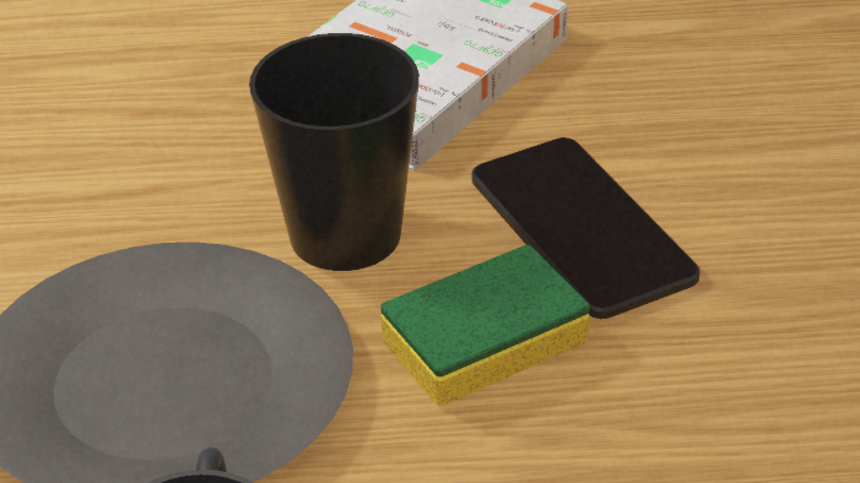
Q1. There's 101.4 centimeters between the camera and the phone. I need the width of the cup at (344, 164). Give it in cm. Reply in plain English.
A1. 7.9 centimeters

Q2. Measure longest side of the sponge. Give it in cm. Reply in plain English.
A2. It's 9.9 centimeters long.

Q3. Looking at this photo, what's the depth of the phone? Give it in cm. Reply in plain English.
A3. It's 101.4 centimeters away.

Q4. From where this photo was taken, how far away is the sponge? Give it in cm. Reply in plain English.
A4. The camera is 92.4 centimeters from the sponge.

